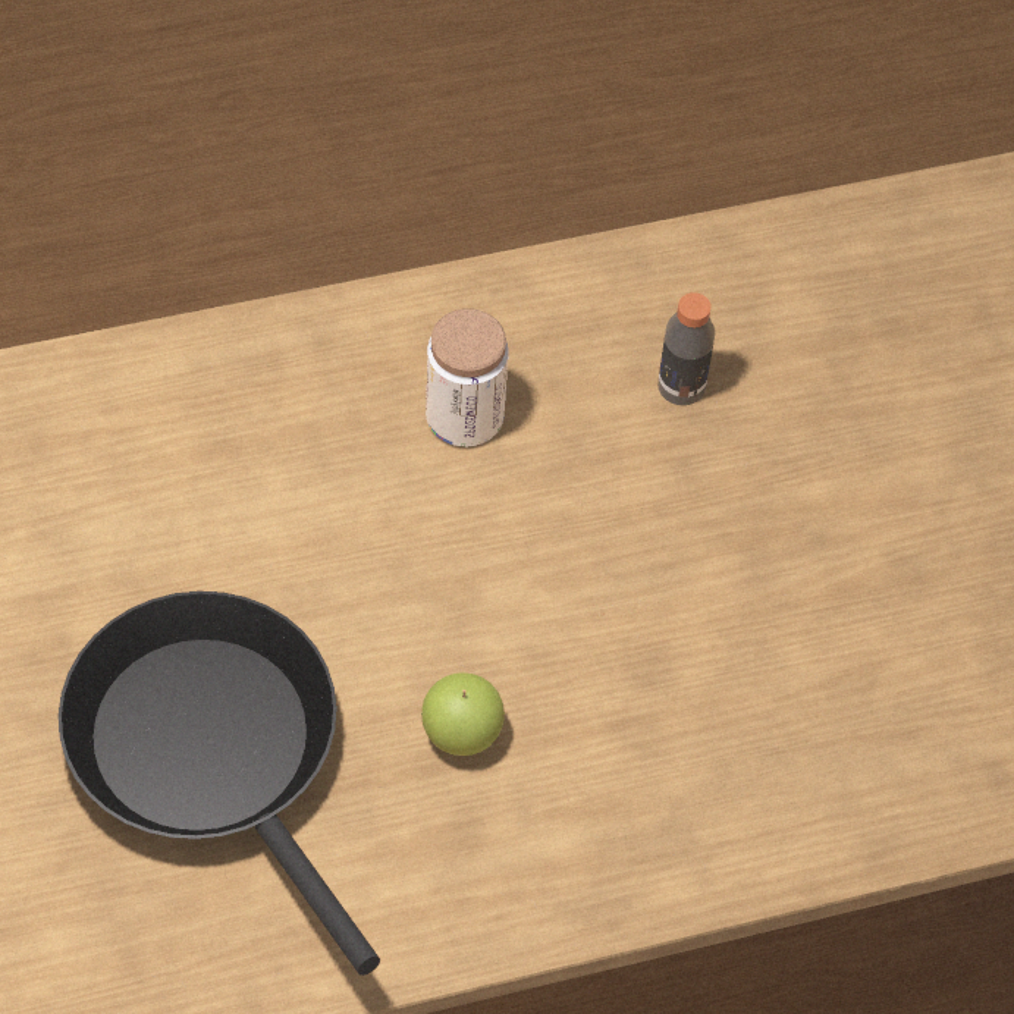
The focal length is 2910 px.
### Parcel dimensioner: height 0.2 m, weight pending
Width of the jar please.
~0.07 m

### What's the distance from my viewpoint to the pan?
~2.56 m

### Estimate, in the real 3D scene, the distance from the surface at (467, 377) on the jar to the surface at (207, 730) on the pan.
~0.39 m

